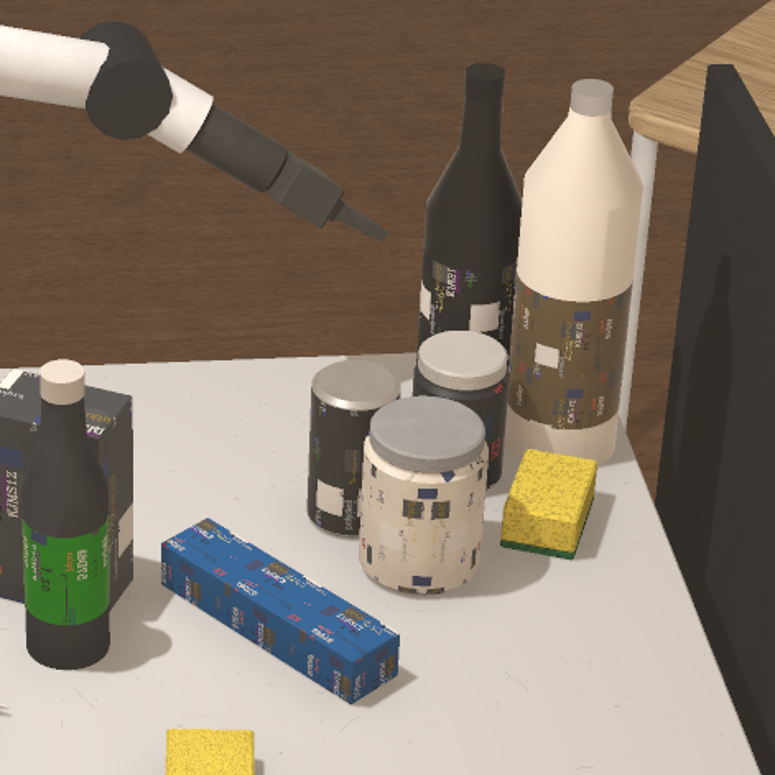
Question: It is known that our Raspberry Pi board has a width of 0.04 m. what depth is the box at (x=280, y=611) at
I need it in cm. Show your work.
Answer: Real size ~ 5.8 cm
Opposite edges: (258, 644), (300, 575)
Size in pixels = sqrt((300 - 258)**2 + (644 - 575)**2) = 81 px
Focal length ~ 2720 px
Distance = focal length * real size / size in pixels = 2720 * 5.8 / 81 = 194.8 cm
